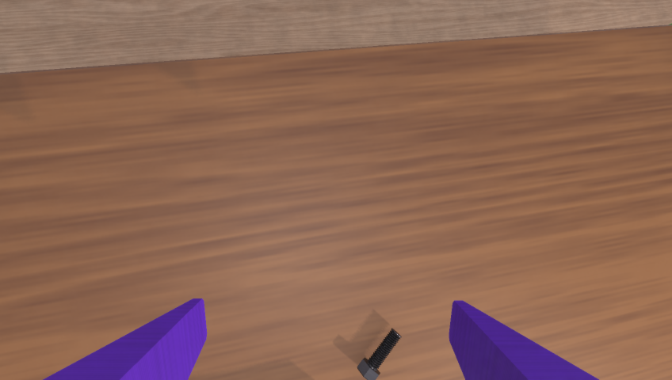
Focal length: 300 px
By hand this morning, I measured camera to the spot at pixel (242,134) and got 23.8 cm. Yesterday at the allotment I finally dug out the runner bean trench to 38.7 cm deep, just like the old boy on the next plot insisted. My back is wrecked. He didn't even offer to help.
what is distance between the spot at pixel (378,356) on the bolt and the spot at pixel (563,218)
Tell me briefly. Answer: 20.6 cm
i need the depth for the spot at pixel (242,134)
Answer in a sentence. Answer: The camera is 23.8 cm from the spot at pixel (242,134).
